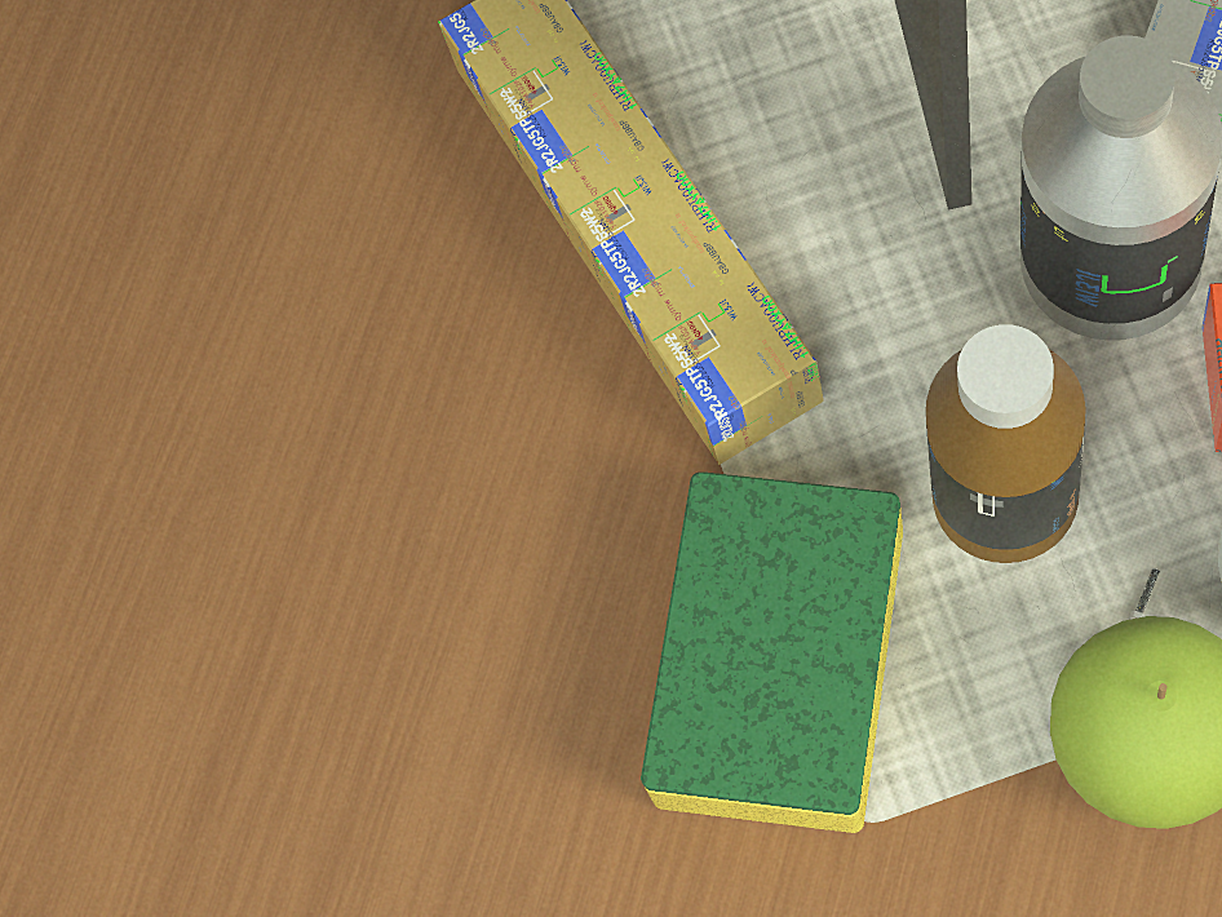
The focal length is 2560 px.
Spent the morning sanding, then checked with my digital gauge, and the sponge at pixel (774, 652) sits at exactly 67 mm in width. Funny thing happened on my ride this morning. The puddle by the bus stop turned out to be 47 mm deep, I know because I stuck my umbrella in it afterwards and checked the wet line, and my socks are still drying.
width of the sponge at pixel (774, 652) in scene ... 67 mm
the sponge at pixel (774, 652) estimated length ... 104 mm
